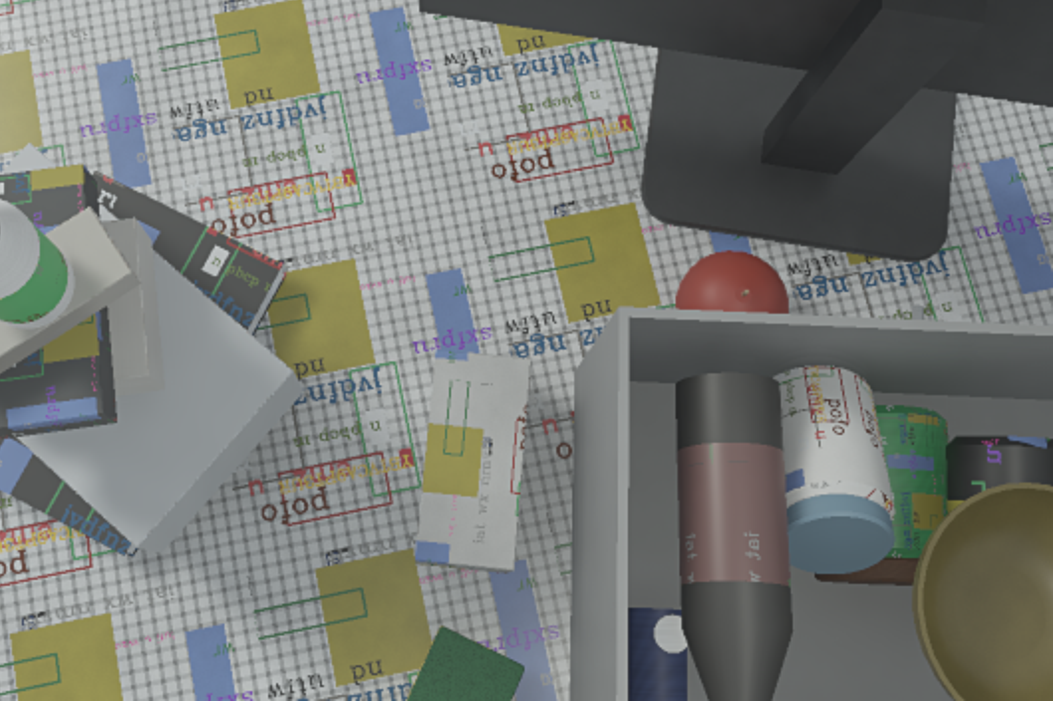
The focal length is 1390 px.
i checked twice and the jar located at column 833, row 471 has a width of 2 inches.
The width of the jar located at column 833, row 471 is 2 inches.
